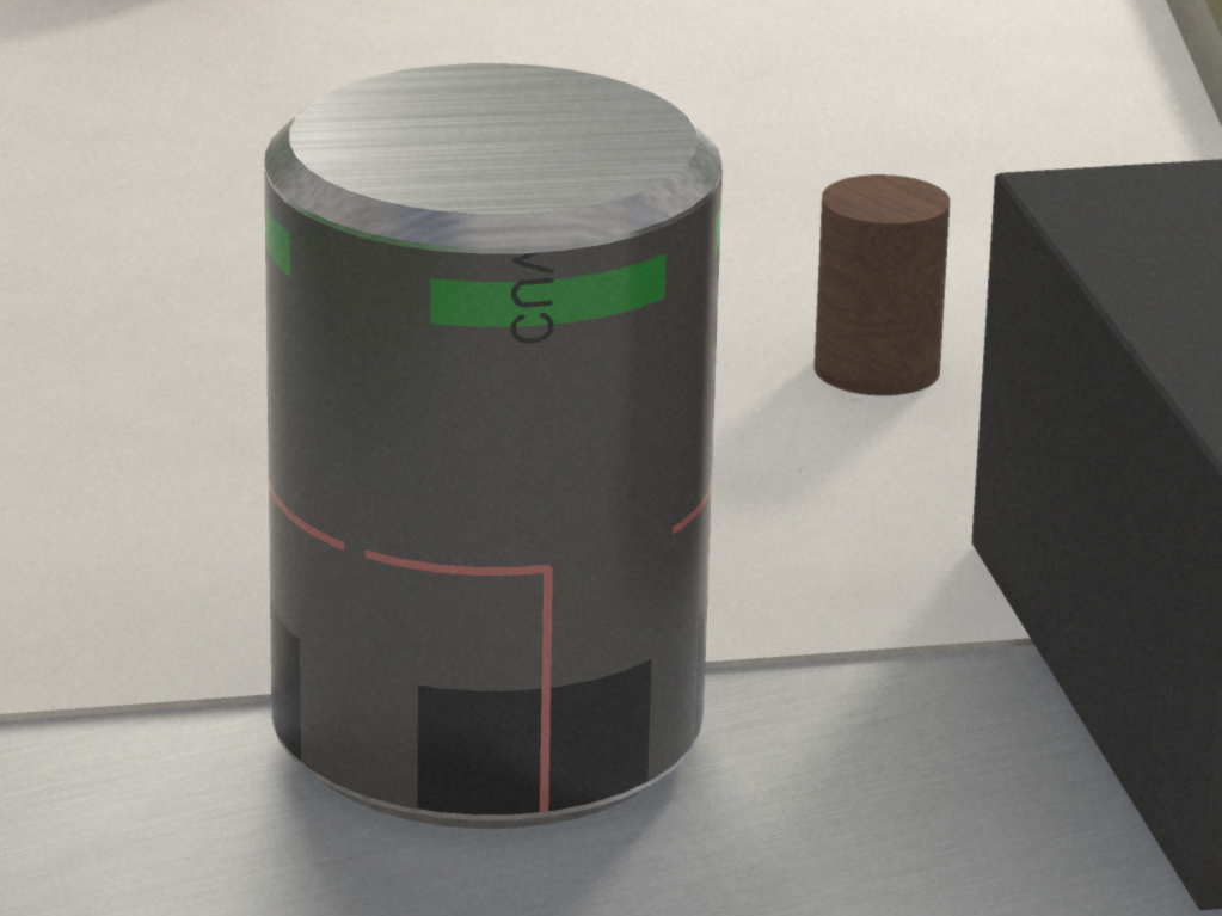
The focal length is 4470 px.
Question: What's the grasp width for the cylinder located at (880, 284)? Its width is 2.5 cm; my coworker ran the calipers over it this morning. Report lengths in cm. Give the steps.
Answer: Actual span = 2.5 cm, as given
Answer: 2.5 cm
